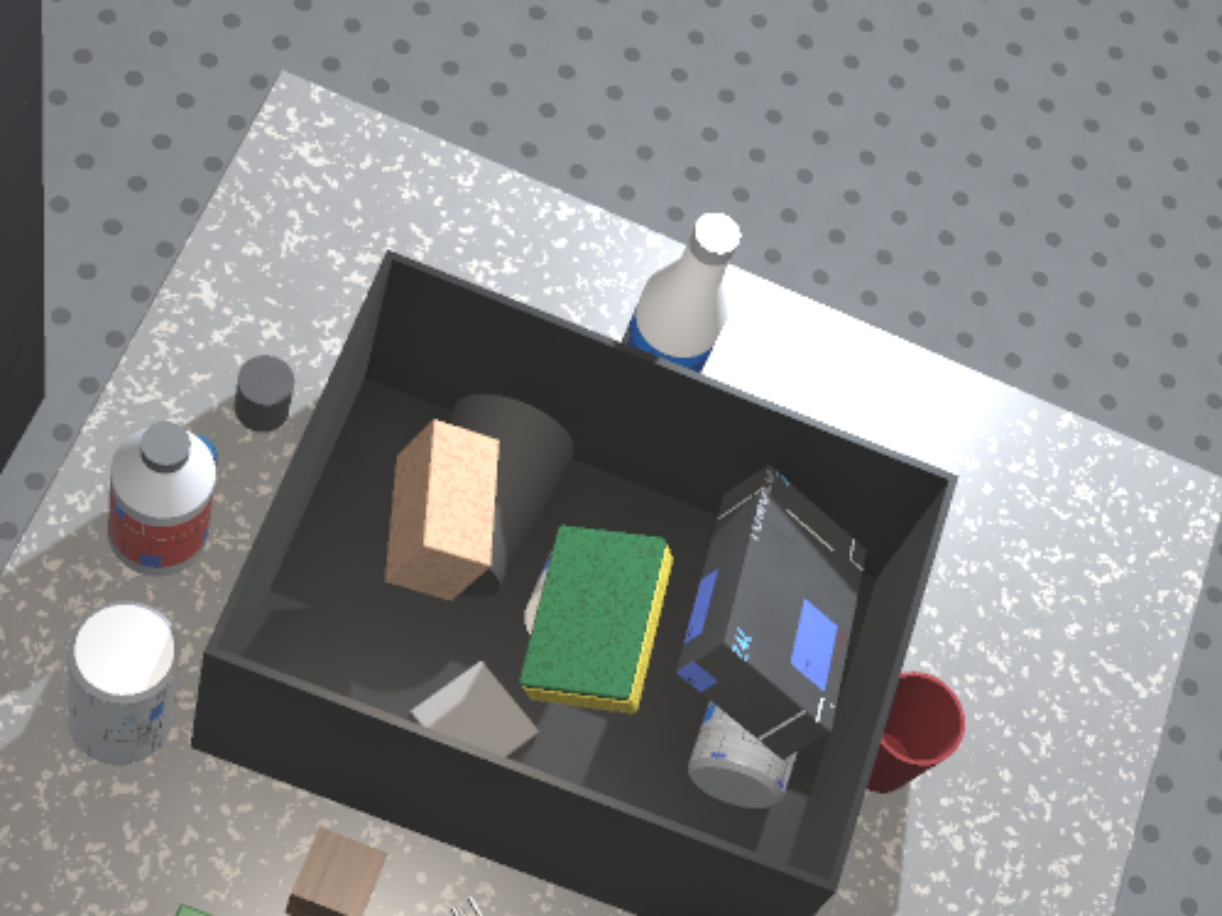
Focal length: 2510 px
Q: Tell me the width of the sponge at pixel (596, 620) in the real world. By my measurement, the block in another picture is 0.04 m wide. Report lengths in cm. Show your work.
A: Distance ≈ 156.4 cm
Edge pixels: (539, 605), (656, 632)
Size in the image = √((656 - 539)² + (632 - 605)²) = 120 px
True size = distance × size in the image / focal length = 156.4 × 120 / 2510 = 7.5 cm
